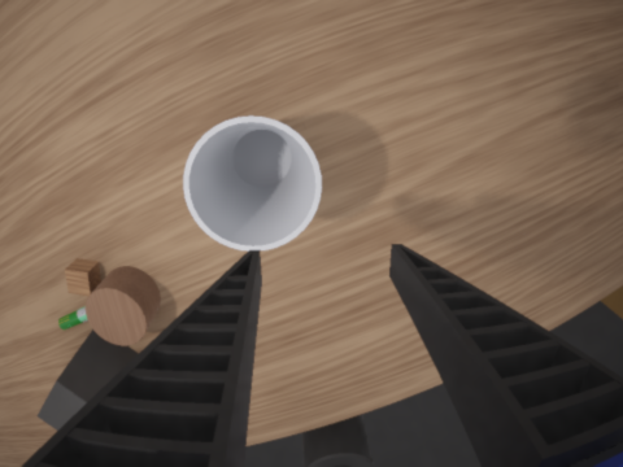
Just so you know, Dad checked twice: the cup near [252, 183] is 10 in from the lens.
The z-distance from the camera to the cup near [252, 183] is 10 in.
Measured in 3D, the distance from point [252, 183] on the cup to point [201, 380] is 8 in.
